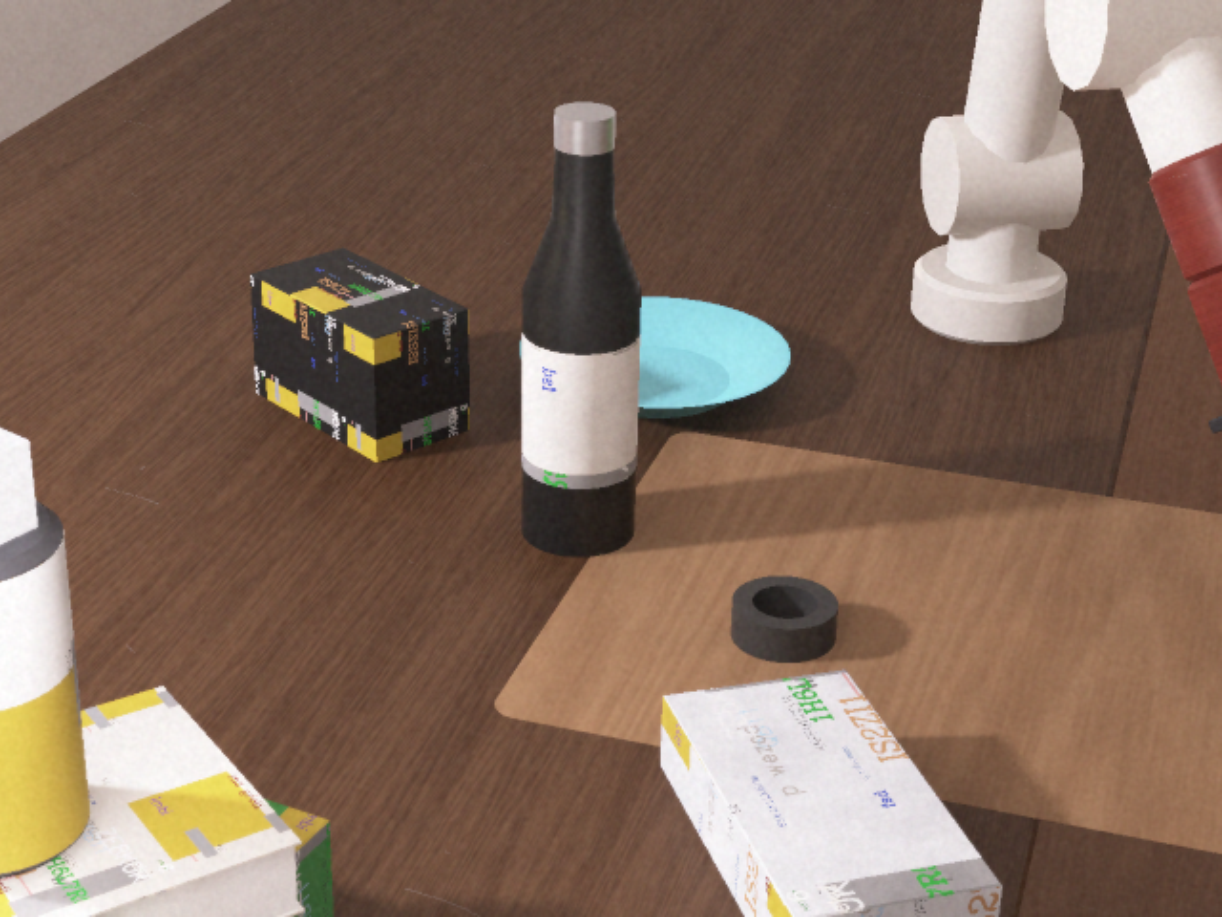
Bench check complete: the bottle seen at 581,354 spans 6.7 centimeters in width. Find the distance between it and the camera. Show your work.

True span ≈ 6.7 cm (your figure)
Edge pixels: (524, 328), (639, 331)
Span in pixels = √((639 − 524)² + (331 − 328)²) = 115 px
Focal length ≈ 2340 px
Depth = focal length × true span ÷ span in pixels = 2340 × 6.7 ÷ 115 = 136.3 cm
